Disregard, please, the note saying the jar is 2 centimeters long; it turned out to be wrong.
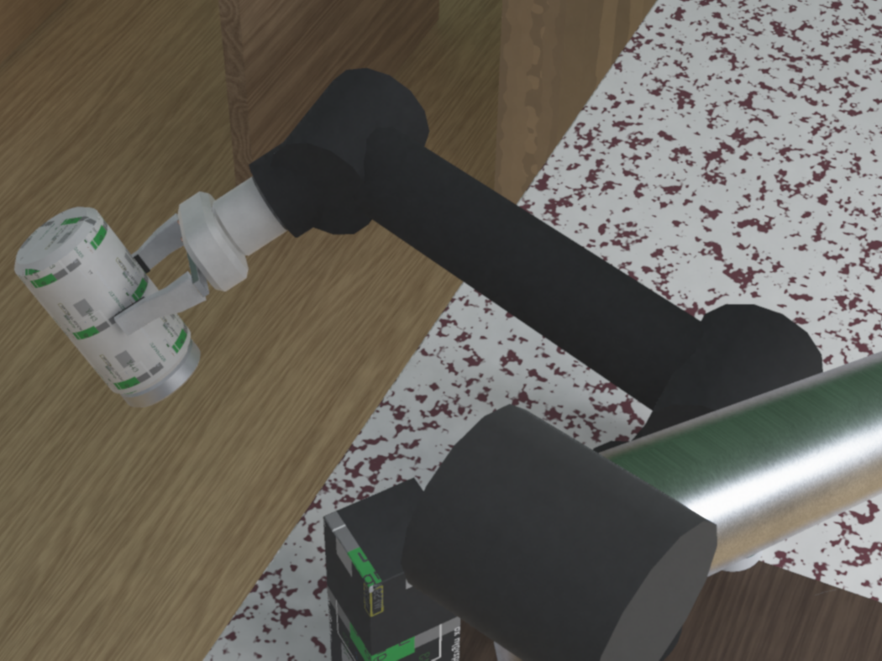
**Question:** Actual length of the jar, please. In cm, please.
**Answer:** 16

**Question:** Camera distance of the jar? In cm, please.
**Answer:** 141

